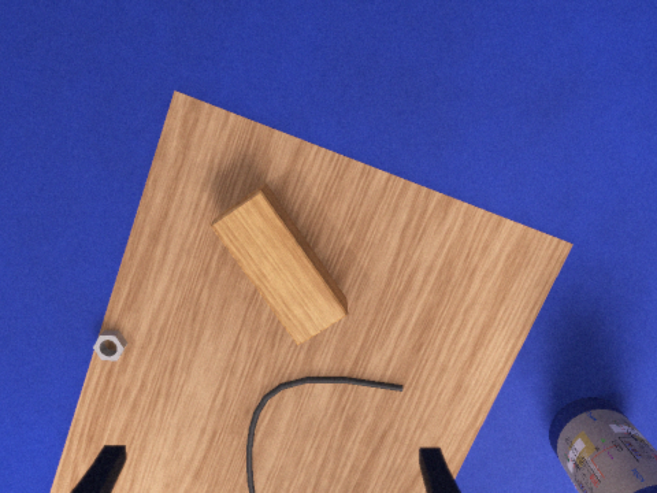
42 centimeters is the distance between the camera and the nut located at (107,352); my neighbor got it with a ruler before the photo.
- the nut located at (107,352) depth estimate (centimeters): 42
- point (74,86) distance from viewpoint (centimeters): 38.2
